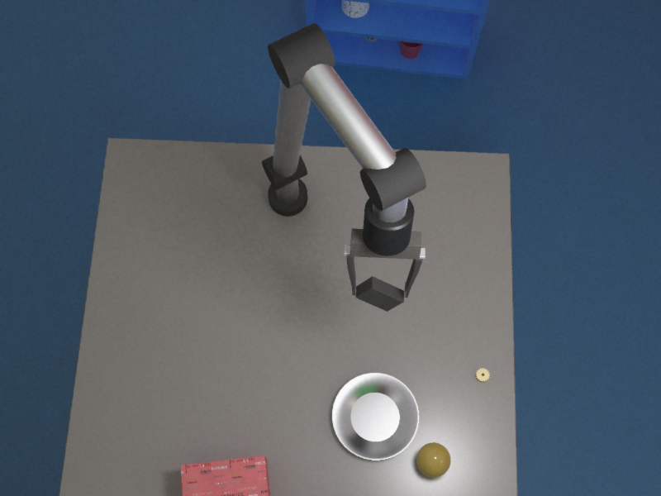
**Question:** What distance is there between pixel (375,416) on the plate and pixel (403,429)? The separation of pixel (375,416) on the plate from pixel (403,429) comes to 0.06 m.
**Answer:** 0.06 m

